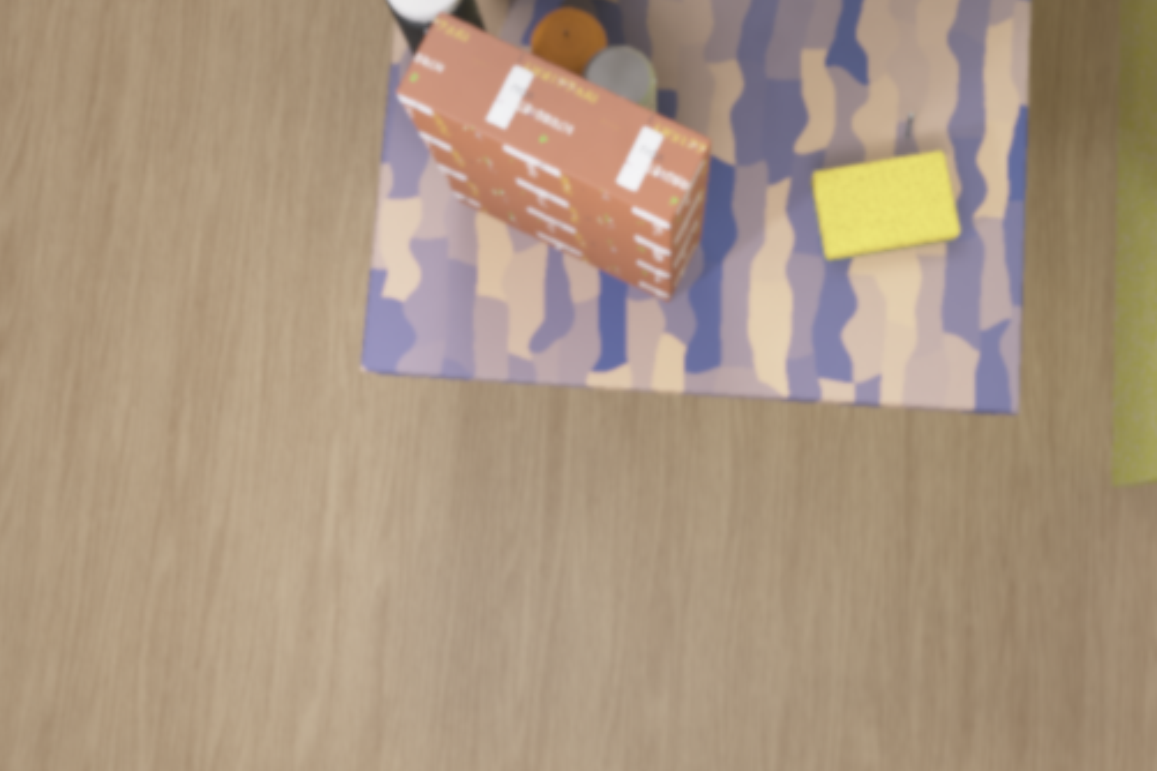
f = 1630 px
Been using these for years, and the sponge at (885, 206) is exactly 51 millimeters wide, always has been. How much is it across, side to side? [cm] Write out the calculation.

Physical size = 5.1 cm (your figure)
There's nothing to calculate: the width is 5.1 cm.
